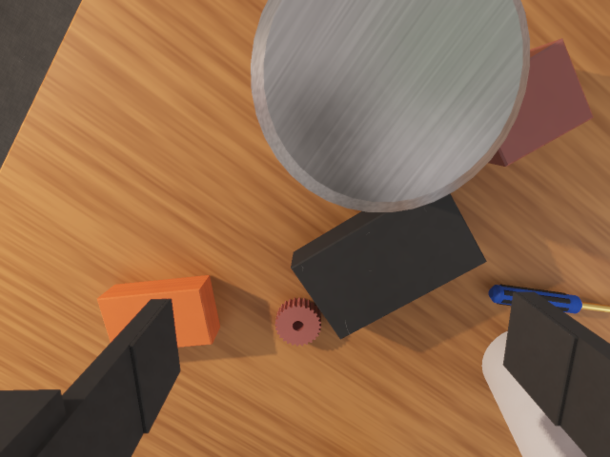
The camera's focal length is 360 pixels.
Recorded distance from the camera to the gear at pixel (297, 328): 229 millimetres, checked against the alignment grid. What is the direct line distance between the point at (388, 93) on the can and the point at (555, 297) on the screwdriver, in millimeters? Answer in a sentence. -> Measured point to point, the point at (388, 93) on the can and the point at (555, 297) on the screwdriver are 194 millimetres apart.
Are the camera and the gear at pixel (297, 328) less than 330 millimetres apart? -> yes
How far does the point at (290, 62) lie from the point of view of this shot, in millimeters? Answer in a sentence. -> Seen from the camera, the point at (290, 62) lies at a depth of 92 millimetres.
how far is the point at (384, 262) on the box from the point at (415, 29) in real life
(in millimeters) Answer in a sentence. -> The vector from the point at (384, 262) on the box to the point at (415, 29) has a length of 126 millimetres.
